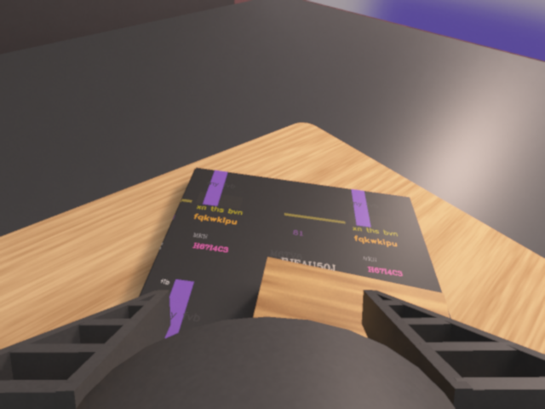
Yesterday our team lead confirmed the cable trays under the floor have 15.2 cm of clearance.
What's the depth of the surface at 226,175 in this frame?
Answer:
21.4 cm
